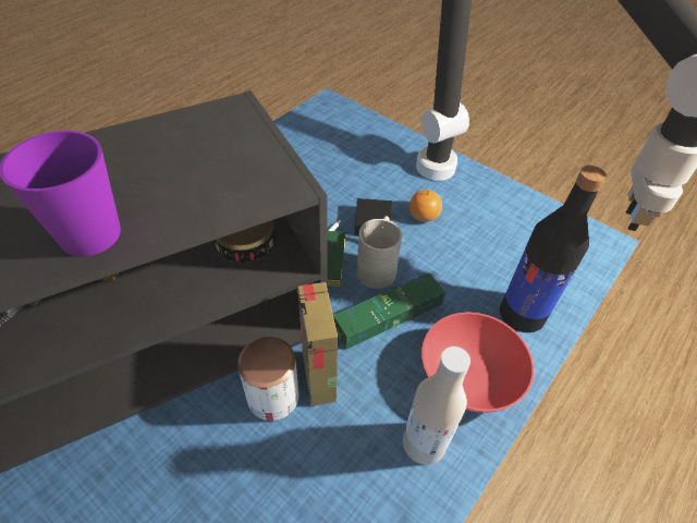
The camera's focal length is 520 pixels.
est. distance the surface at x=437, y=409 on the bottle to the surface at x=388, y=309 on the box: 25.1 cm
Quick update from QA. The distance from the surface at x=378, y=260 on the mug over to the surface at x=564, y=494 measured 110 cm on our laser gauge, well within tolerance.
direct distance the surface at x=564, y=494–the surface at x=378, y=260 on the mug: 110 cm
